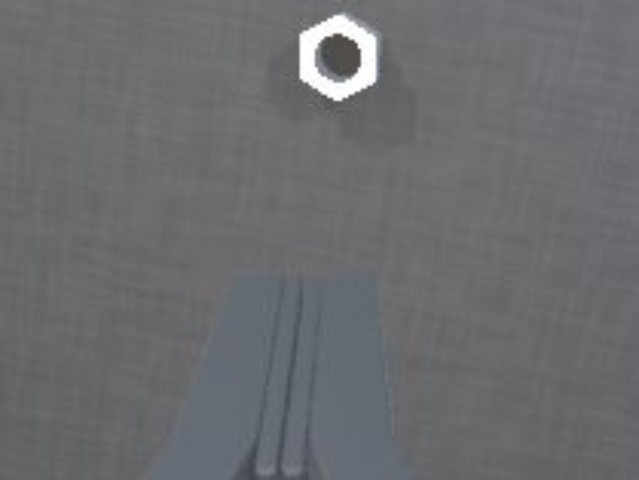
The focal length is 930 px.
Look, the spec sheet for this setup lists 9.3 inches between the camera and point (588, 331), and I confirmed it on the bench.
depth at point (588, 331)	9.3 inches.
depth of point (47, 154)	9.7 inches.
